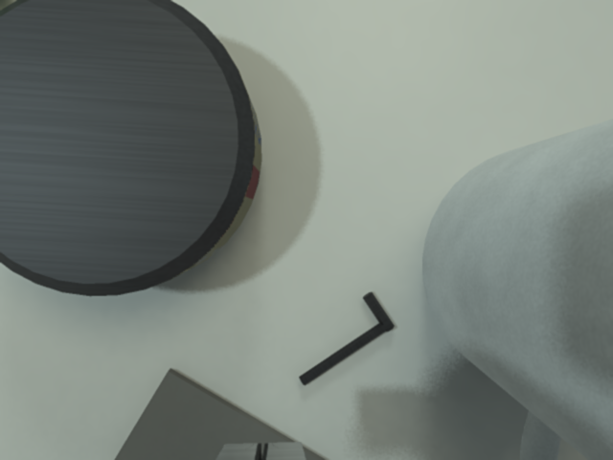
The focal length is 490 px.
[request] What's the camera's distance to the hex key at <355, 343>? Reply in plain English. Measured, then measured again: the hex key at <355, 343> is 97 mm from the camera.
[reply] The depth is 97 mm.
